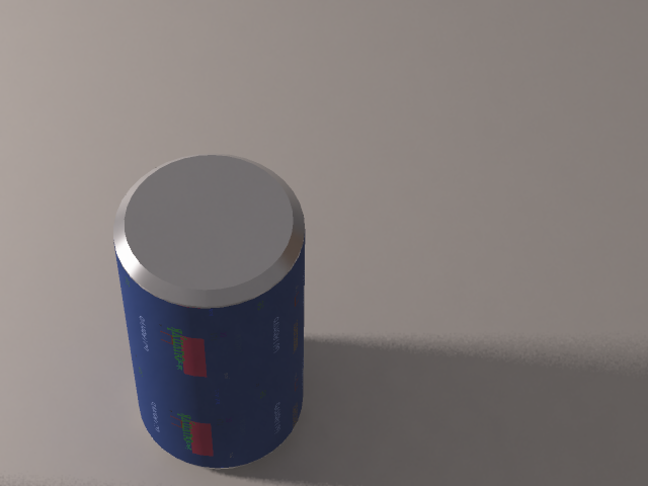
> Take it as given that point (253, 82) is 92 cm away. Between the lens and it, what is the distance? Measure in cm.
92 cm
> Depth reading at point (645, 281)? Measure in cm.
84.1 cm
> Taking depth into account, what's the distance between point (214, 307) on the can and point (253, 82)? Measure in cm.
29.3 cm
